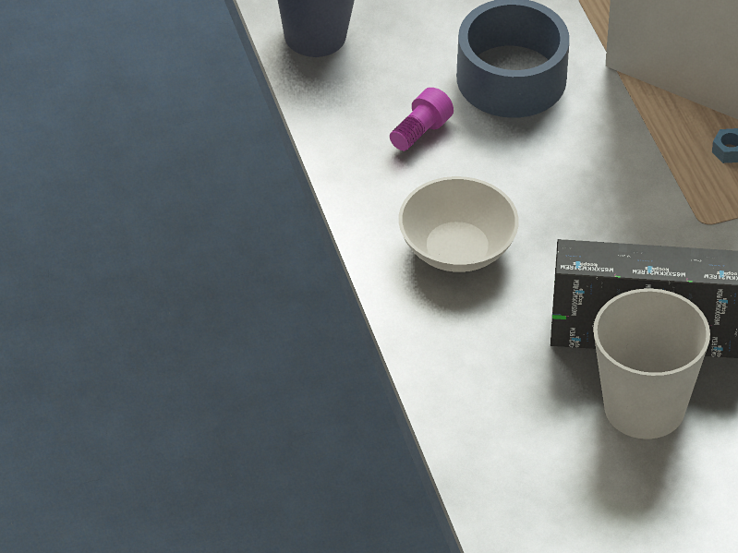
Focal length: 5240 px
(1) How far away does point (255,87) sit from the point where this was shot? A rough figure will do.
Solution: 5.4 m or so.
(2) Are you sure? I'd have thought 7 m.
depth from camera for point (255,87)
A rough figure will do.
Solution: Looks like 5.4 m.
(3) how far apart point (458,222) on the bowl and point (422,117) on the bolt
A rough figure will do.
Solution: Approximately 0.1 m.
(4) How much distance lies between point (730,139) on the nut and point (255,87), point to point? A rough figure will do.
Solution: Close to 1.2 m.
